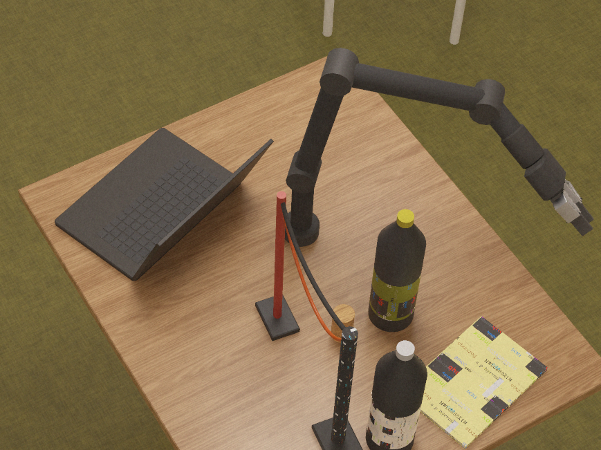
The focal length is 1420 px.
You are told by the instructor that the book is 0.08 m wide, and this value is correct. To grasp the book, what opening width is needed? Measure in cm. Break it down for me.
Actual size = 8.0 cm (as stated)
No estimate is needed, so the answer is 8.0 cm.
